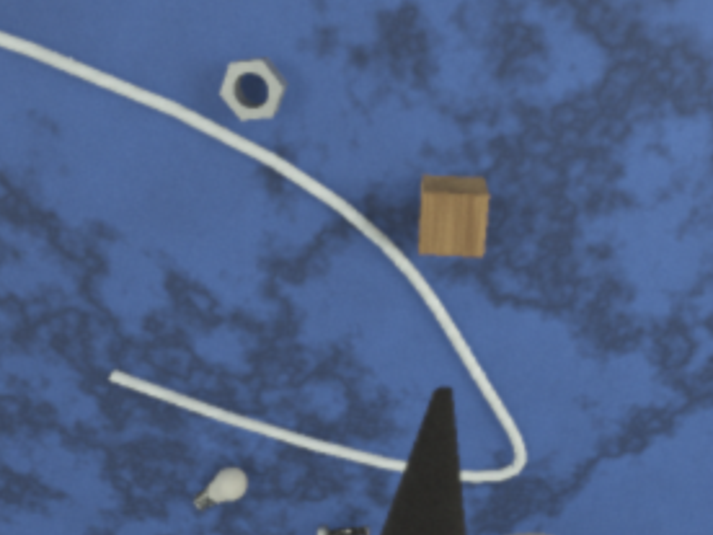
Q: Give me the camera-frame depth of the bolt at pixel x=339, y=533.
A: 43.2 centimeters
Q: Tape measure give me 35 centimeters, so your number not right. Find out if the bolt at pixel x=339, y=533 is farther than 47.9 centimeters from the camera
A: no
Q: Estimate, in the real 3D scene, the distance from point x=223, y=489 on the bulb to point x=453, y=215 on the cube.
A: 17.9 centimeters
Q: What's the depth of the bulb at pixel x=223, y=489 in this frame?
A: 33.6 centimeters
